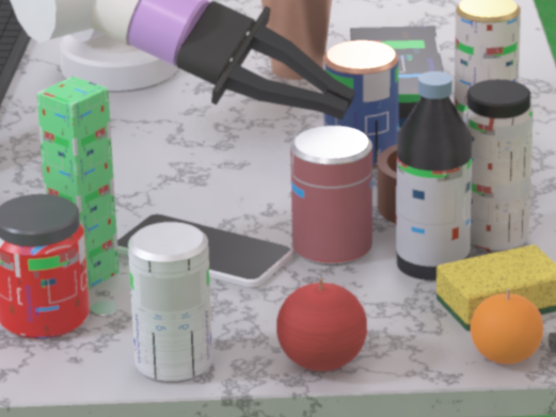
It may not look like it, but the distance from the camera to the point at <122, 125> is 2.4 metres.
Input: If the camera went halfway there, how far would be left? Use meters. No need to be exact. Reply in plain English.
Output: It works out to 1.2 metres.
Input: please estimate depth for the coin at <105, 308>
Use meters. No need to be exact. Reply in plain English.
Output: The coin at <105, 308> is at a depth of 2.1 metres.
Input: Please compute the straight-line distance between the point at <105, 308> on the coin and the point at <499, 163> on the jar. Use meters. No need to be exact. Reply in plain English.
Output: The segment joining the point at <105, 308> on the coin and the point at <499, 163> on the jar has a length of 0.4 metres.
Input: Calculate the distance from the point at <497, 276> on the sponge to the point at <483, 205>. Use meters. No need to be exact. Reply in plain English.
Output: Measured point to point, the point at <497, 276> on the sponge and the point at <483, 205> are 0.1 metres apart.
